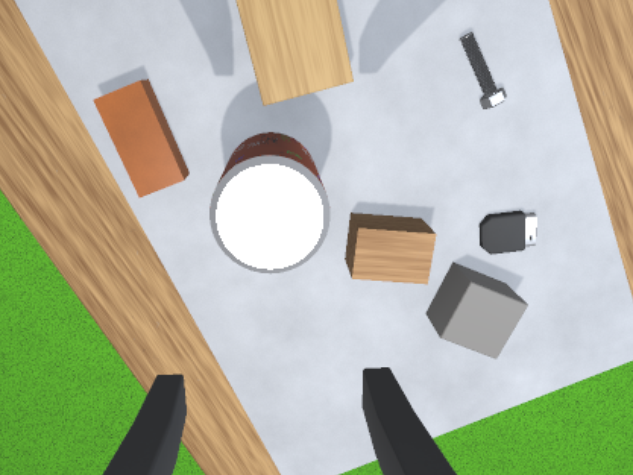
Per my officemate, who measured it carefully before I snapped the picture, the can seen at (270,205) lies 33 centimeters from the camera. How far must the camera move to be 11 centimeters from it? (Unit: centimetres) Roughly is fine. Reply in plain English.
Going by the figure you gave, it's 22 centimeters.

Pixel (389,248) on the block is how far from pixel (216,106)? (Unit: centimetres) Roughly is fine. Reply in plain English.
I get 16 centimeters.

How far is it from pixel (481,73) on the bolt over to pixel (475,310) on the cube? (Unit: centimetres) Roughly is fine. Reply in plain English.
I get 16 centimeters.

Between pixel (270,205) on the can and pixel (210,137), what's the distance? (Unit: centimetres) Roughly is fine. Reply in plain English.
It comes to 13 centimeters.

